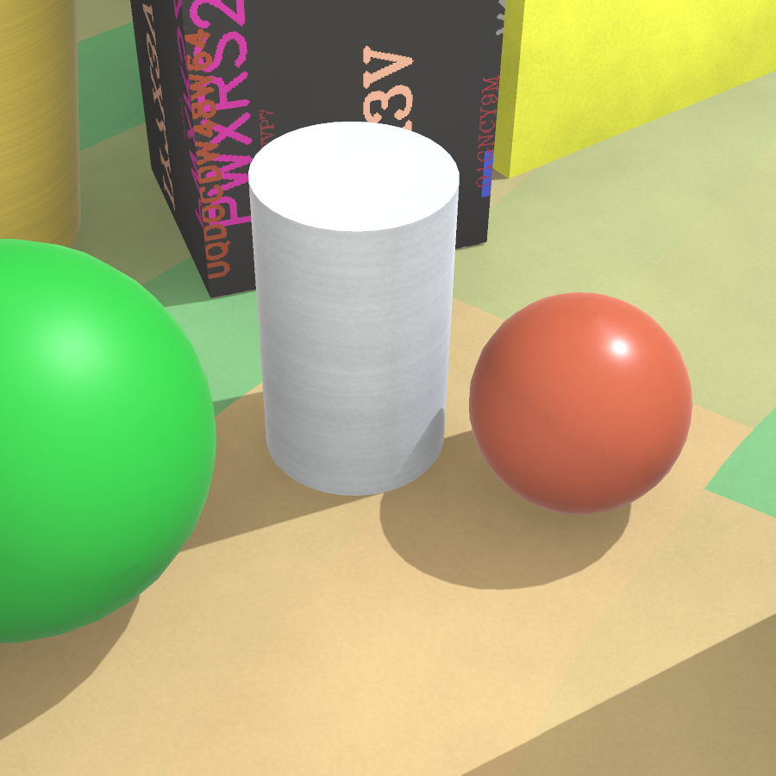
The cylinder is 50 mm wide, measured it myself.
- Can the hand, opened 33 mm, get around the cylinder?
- no
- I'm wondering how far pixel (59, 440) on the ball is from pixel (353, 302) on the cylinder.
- about 83 mm
